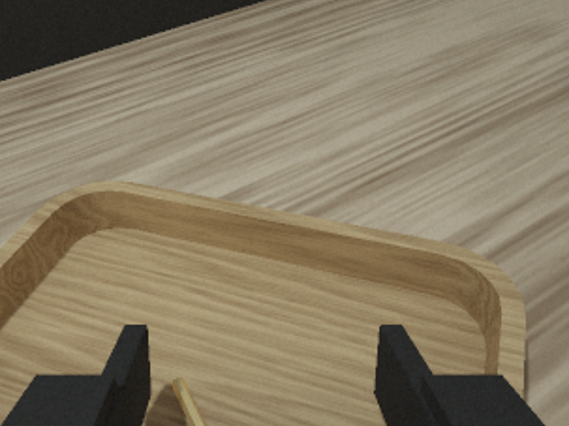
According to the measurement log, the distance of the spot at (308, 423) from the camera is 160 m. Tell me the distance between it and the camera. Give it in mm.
About 157 mm, going by the photo. Is 160 m a typo?
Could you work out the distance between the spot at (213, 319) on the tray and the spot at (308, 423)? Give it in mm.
49 mm.
